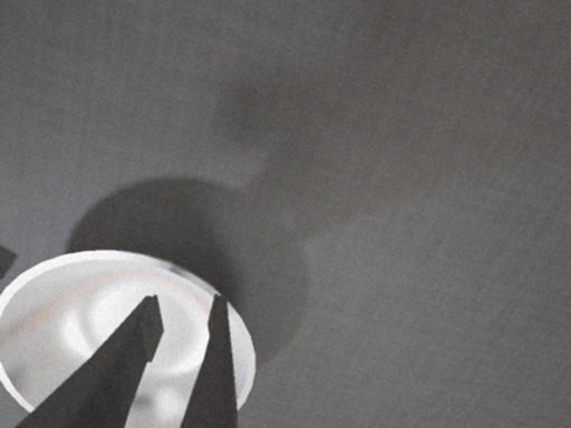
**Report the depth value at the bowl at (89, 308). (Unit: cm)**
16.3 cm

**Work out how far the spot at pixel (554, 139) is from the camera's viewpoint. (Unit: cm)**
14.3 cm

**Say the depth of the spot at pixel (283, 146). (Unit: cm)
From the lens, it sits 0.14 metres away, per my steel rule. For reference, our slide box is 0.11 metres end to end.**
14 cm

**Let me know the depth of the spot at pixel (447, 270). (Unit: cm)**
16.5 cm

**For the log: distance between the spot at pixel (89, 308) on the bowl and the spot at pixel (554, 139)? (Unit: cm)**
20.4 cm

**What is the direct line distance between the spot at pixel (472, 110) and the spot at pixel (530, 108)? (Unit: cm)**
2.2 cm

